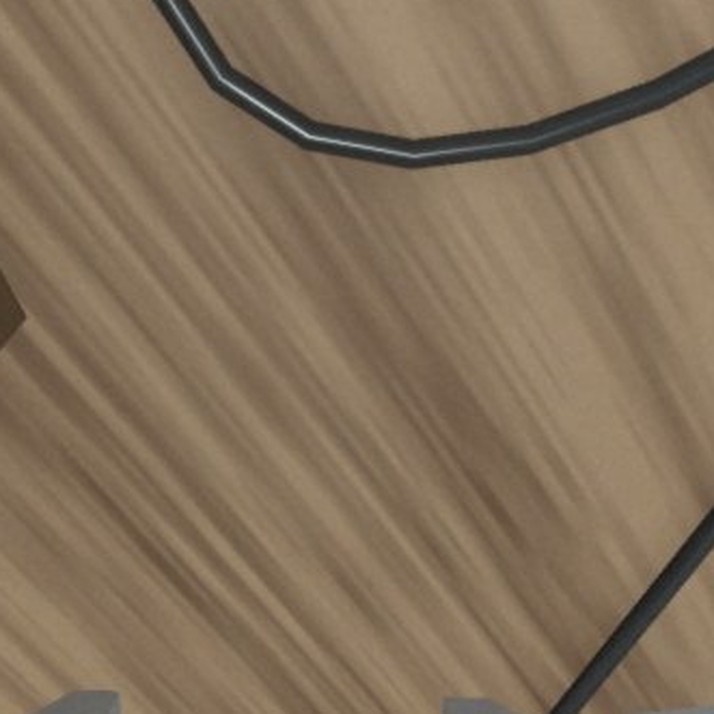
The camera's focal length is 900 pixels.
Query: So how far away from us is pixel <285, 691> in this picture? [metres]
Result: Relative to the camera, pixel <285, 691> sits at a depth of 0.161 m.
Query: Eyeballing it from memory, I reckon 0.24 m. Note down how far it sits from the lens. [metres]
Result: The distance between the lens and pixel <285, 691> is 0.161 m.
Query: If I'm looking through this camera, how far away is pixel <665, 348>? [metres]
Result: The depth of pixel <665, 348> is 0.139 m.
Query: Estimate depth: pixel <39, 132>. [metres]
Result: Measured from the camera, pixel <39, 132> is 0.122 m away.
